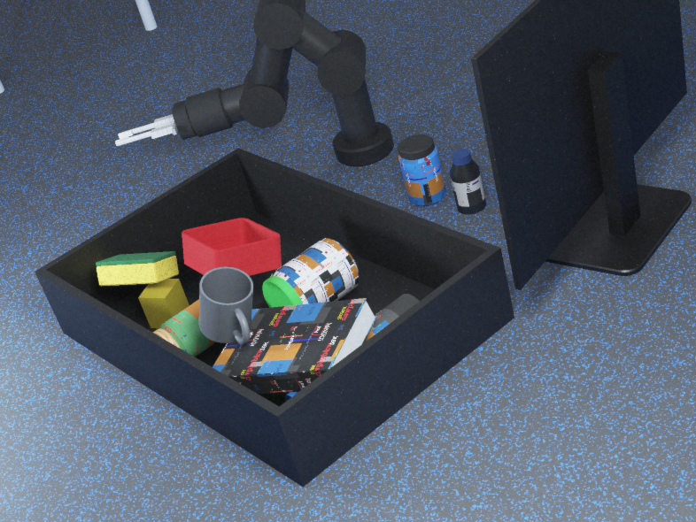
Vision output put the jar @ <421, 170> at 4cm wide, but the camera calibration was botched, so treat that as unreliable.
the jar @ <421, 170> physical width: 6cm
